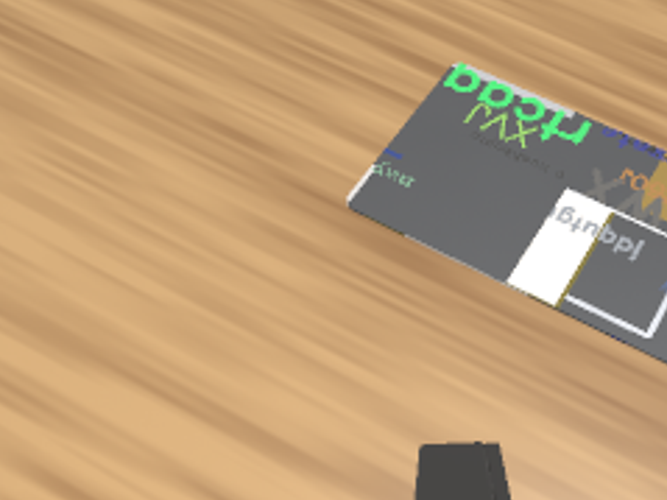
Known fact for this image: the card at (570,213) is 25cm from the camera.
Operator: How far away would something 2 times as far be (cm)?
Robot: That comes to 50 centimetres.
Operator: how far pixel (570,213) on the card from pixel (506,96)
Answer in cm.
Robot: 3.9 centimetres
